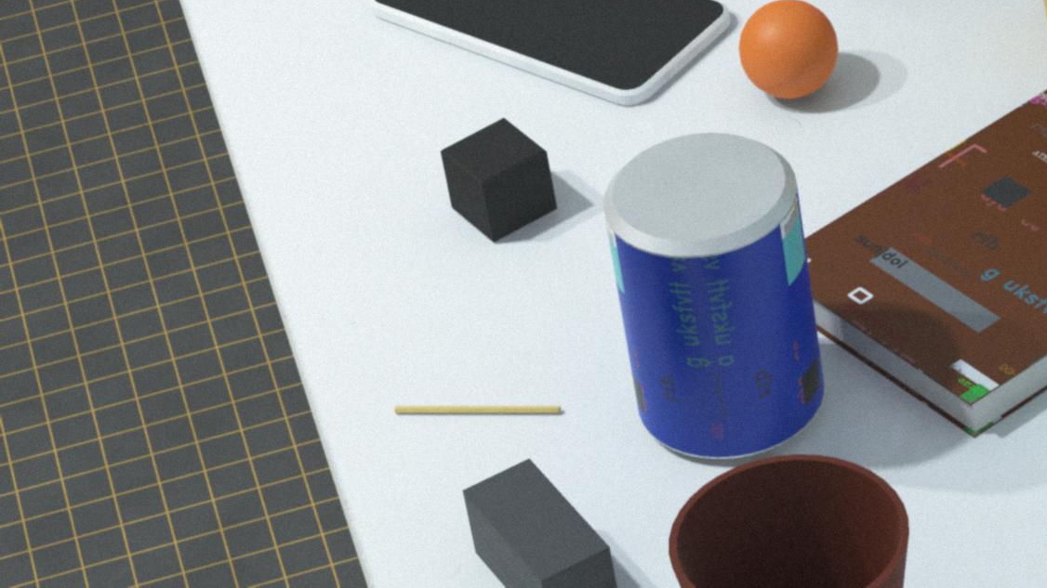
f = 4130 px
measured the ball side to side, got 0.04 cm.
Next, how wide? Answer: That 0.04 cm doesn't fit this picture. I'd estimate 0.04 meters.
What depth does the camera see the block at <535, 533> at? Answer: I'd say 1.54 meters.
